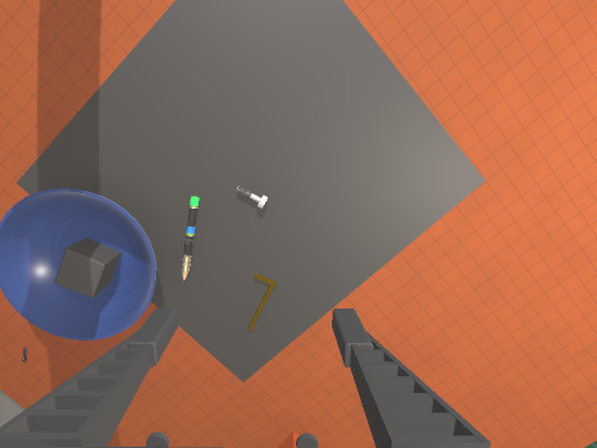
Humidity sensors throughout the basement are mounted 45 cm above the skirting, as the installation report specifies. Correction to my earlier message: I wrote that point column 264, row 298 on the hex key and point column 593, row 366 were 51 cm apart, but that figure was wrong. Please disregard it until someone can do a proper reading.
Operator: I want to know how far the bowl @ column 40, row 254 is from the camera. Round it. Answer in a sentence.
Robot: It's 35 cm away.
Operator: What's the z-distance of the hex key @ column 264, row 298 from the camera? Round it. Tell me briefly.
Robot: 40 cm or so.
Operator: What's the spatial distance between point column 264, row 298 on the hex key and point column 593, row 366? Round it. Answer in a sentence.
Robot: It's about 44 cm.
